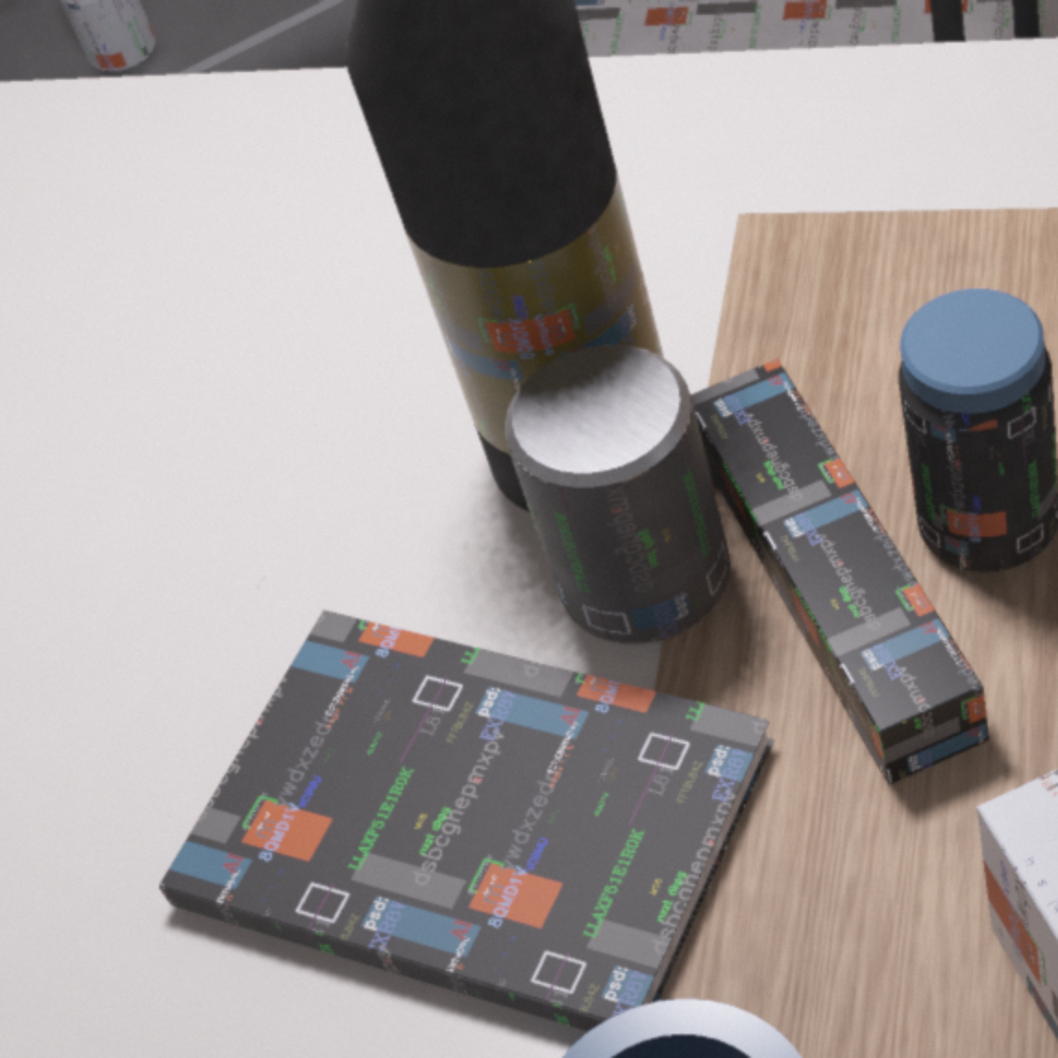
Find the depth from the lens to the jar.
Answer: The distance between the lens and the jar is 87.5 cm.
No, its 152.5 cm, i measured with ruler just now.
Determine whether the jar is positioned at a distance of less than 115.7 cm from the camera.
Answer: no
